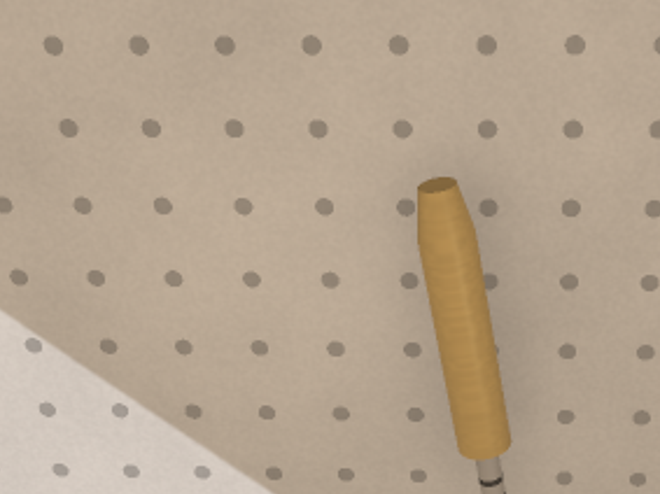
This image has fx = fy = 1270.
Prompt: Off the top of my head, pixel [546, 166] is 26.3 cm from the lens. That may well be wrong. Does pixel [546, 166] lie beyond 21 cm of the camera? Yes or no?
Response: No.

